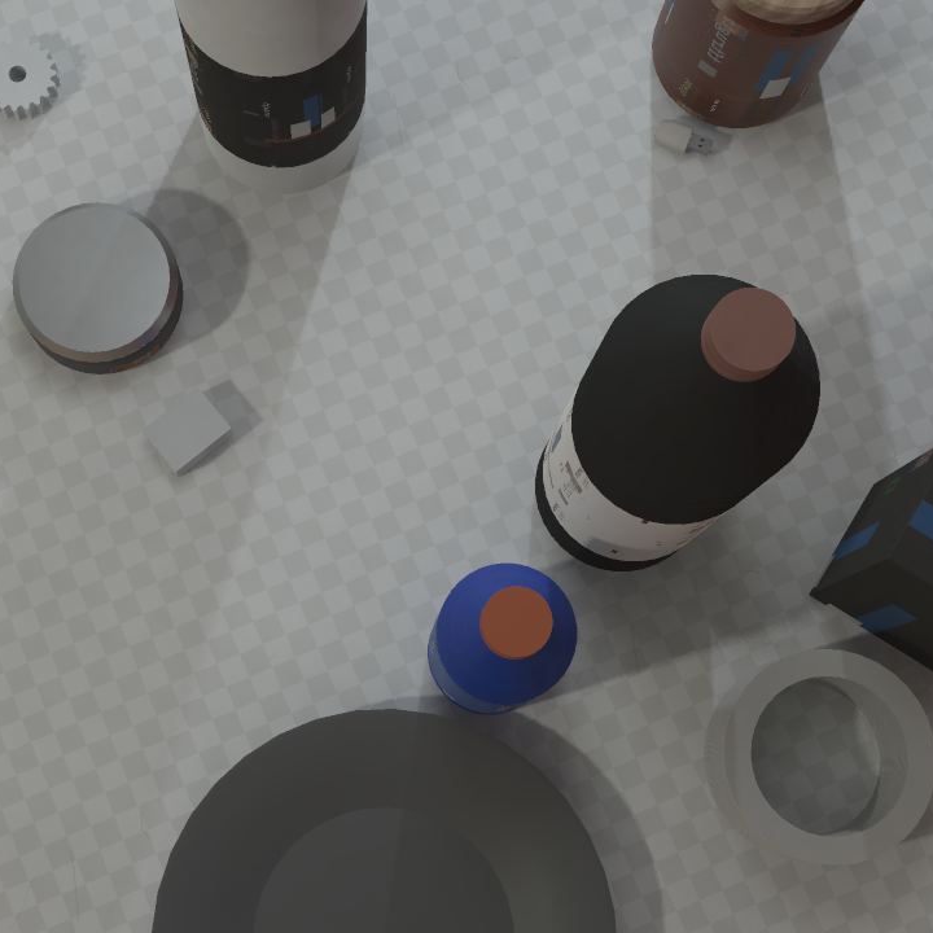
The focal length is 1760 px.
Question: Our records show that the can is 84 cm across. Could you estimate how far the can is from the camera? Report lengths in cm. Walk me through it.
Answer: 84 cm can't be right, so I'll go by the picture.
Real span ≈ 8.4 cm
Edge pixels: (30, 333), (167, 242)
Span in the image = √((167 - 30)² + (333 - 242)²) = 164 px
Depth = focal length × real span / span in the image = 1760 × 8.4 / 164 = 90.1 cm
